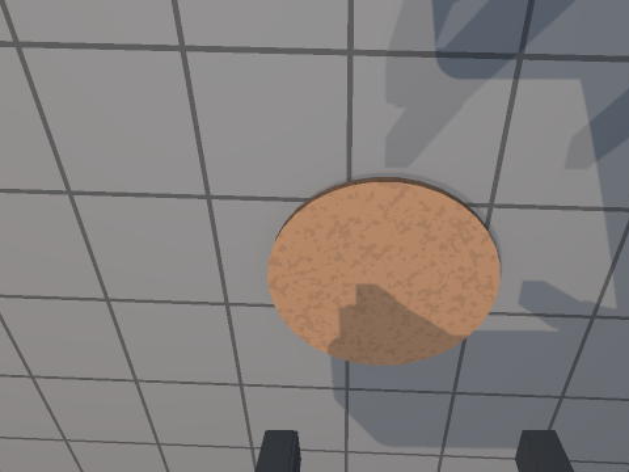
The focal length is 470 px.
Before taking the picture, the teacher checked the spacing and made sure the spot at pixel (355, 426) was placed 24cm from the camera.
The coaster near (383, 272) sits 18cm from the camera.
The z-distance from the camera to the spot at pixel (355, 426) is 24cm.
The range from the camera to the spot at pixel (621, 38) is 13cm.
